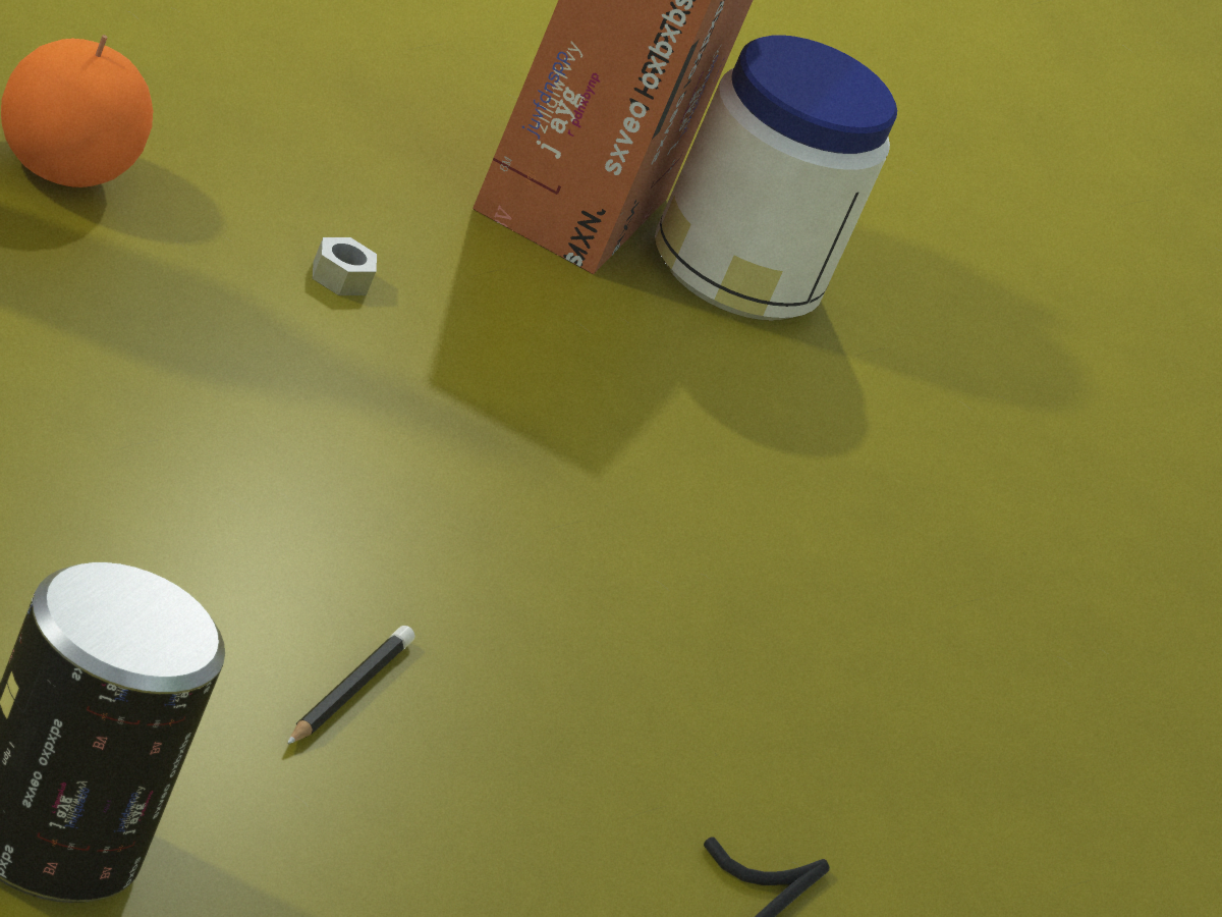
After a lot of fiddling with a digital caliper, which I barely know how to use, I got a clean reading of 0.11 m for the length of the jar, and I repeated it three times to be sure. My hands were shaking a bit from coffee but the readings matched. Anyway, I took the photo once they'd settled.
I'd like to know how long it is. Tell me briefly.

The true length of the jar, not its pixel size, is 0.11 m.

